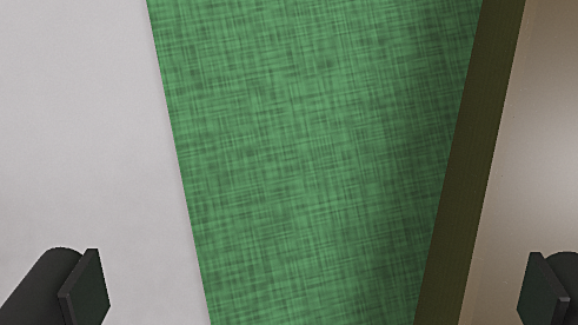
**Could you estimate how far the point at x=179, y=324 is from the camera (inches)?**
7.9 in

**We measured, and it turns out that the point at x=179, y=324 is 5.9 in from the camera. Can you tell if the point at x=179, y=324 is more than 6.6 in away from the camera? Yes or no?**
No

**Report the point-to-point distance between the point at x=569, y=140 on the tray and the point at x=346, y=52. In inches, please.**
3 in

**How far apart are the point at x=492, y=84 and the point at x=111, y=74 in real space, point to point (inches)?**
4.3 in

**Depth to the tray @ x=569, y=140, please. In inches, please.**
6 in

